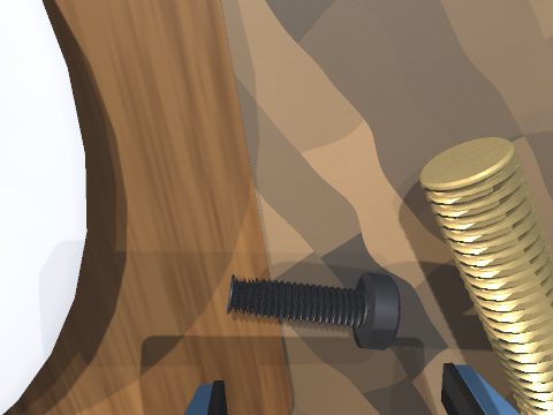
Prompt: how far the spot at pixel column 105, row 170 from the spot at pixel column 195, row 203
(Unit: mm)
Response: 22 millimeters

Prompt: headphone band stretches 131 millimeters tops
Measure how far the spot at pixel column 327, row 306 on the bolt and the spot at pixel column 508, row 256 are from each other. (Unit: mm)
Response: 42 millimeters

